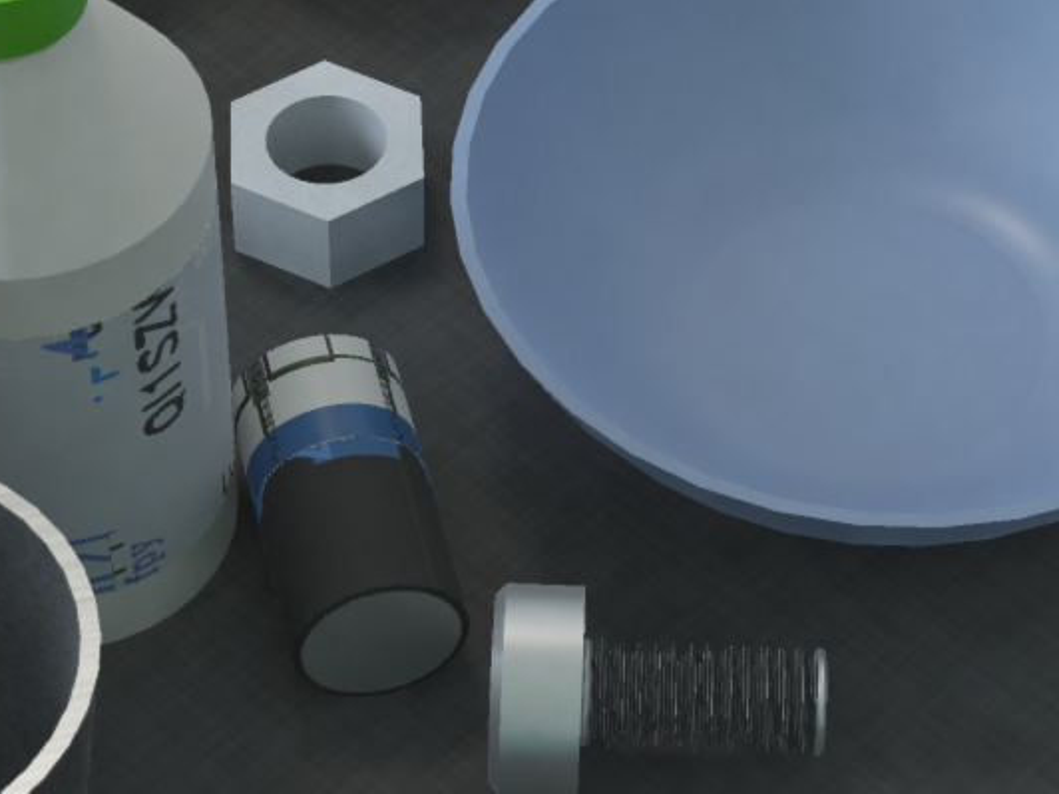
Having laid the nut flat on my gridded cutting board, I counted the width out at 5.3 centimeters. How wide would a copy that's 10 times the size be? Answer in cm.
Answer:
53 centimeters
